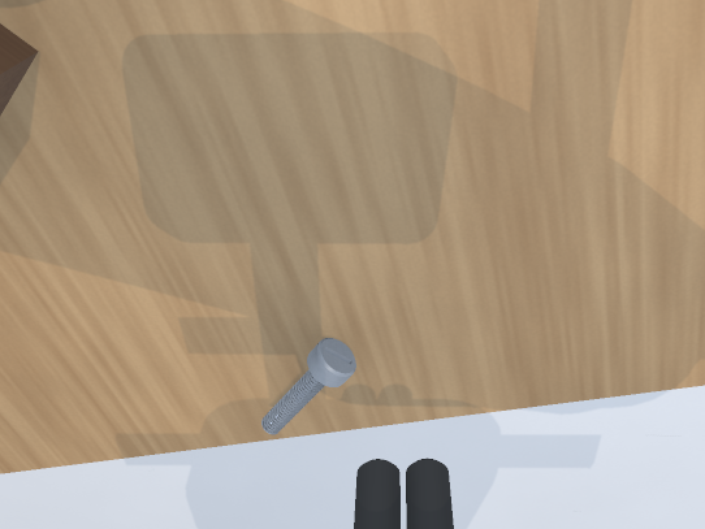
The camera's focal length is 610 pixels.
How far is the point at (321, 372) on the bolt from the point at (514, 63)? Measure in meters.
0.083
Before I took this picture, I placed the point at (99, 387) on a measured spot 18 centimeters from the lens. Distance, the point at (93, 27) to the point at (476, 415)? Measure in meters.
0.135
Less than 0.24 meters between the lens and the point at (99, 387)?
yes
